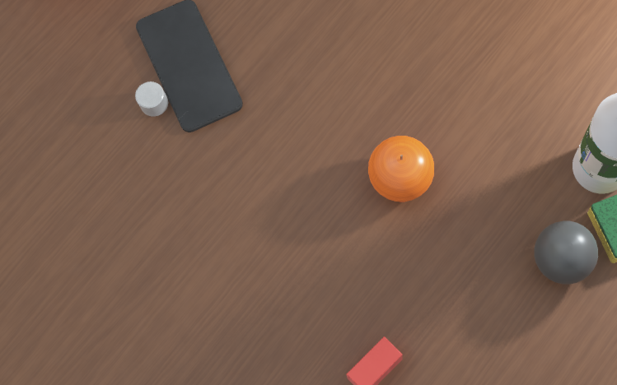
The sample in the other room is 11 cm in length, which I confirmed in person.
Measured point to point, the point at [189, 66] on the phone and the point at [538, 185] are 40 cm apart.
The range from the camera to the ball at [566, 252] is 107 cm.
